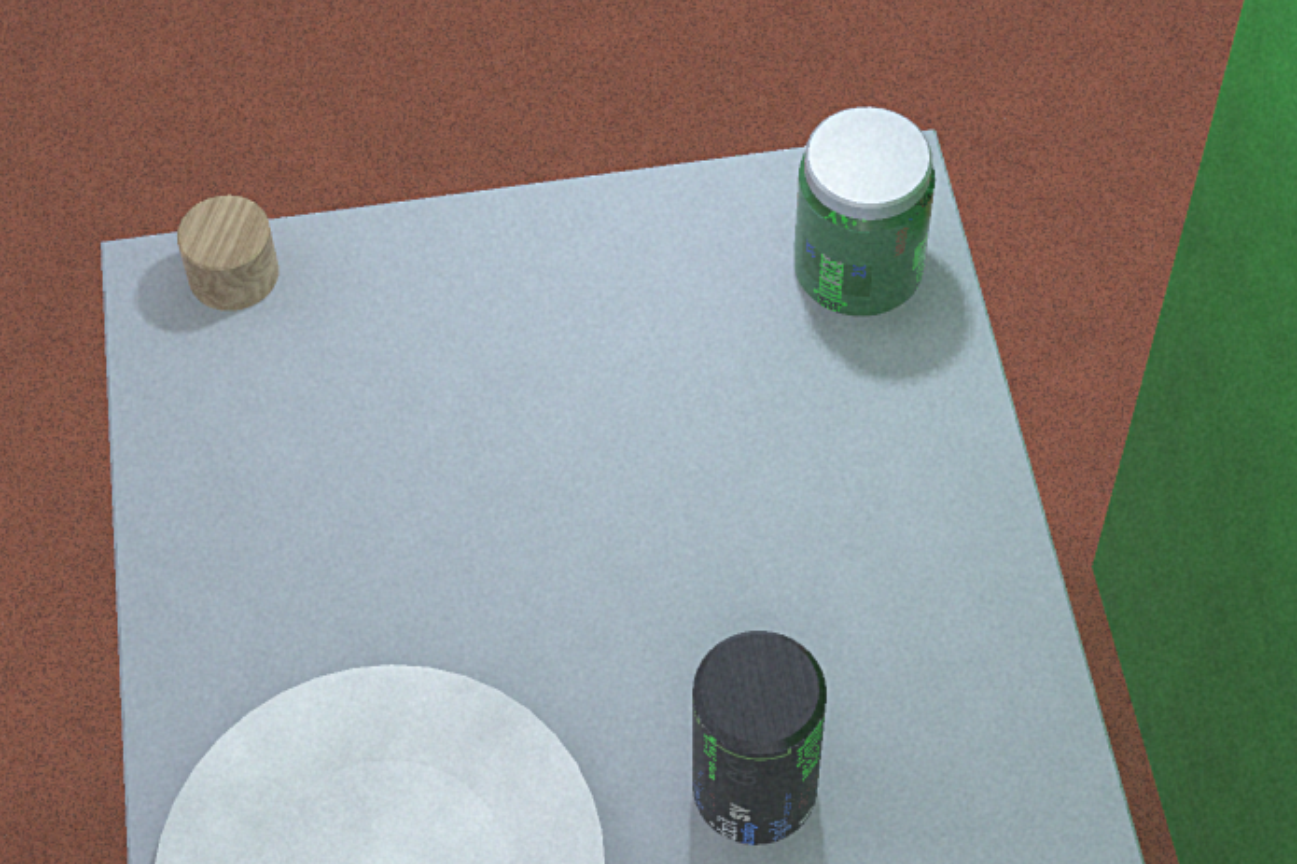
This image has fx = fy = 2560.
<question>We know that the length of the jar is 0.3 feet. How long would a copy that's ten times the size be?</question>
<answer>3 feet.</answer>
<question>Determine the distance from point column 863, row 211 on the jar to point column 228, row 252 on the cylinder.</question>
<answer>0.9 feet.</answer>
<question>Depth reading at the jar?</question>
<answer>3.4 feet.</answer>
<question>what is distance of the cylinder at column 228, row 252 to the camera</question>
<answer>3.6 feet.</answer>
